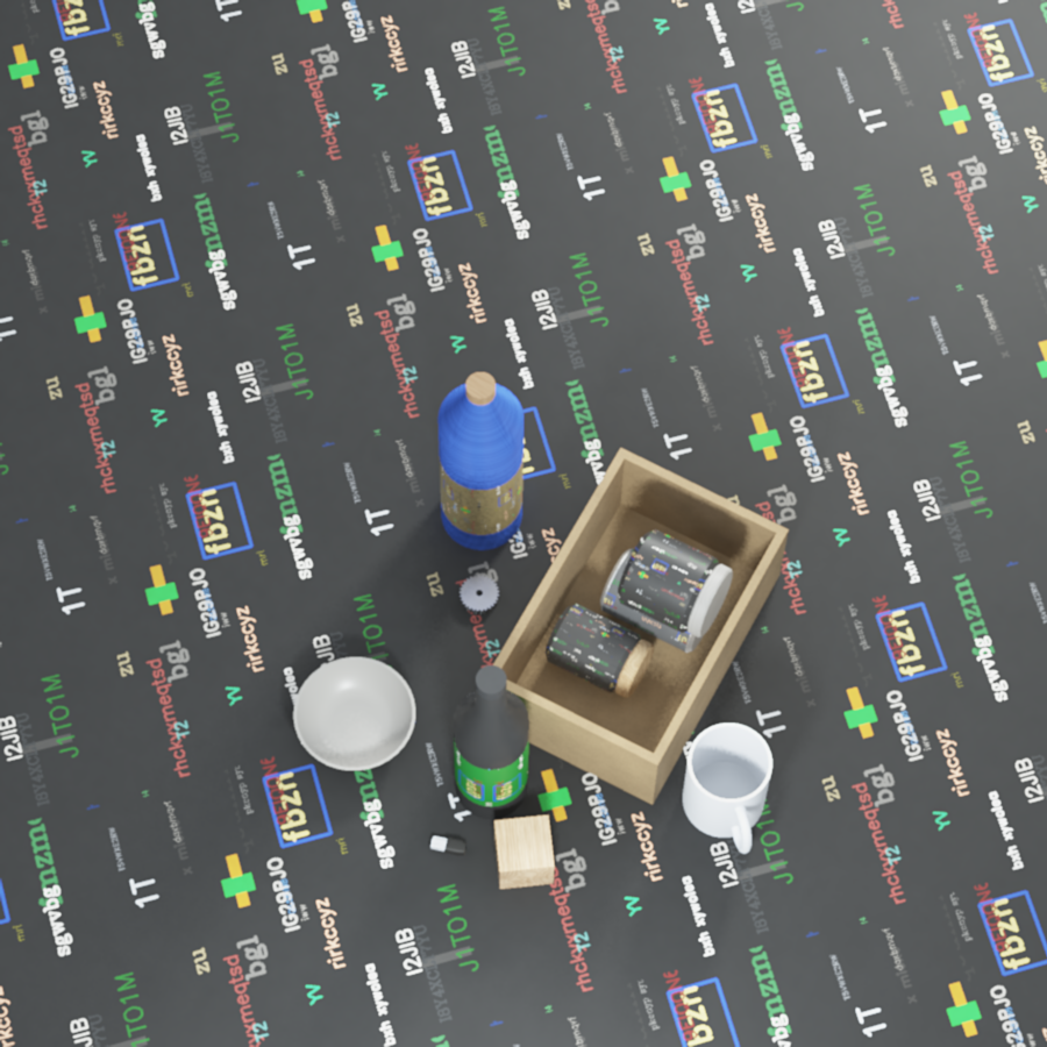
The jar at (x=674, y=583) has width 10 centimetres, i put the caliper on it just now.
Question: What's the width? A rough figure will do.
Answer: 10 centimetres

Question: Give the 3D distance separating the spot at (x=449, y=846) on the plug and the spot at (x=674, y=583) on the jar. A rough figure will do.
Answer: 34 centimetres

